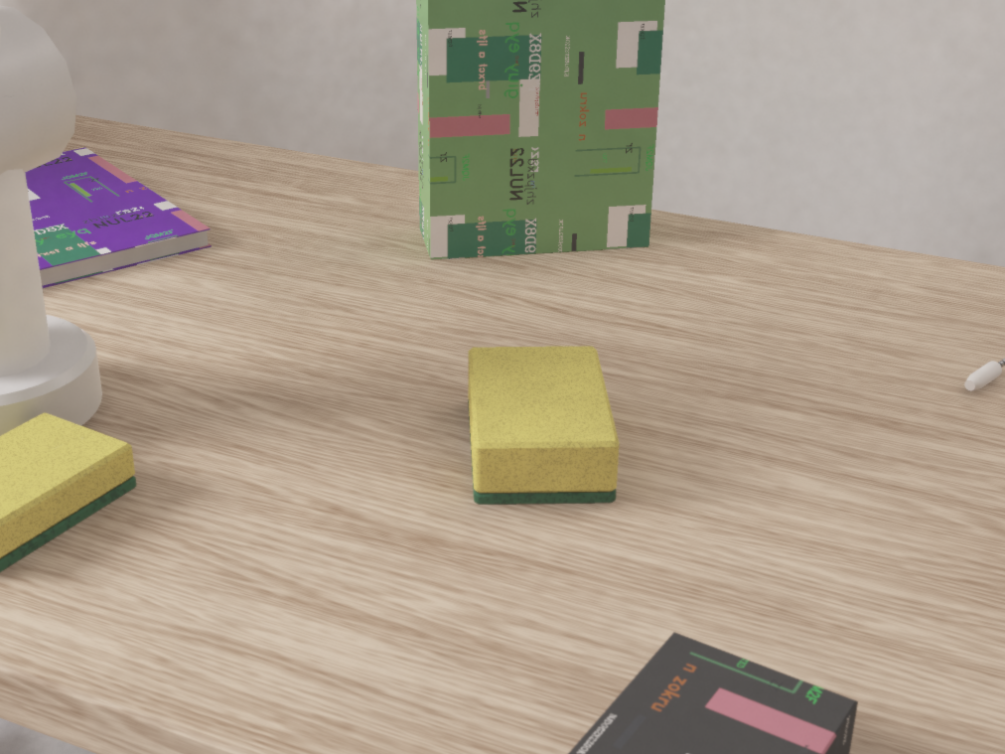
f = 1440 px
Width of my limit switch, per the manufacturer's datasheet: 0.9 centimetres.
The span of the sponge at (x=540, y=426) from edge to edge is 6.8 centimetres.
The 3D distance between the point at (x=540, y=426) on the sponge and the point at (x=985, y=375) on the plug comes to 26.9 centimetres.
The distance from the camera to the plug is 78.3 centimetres.
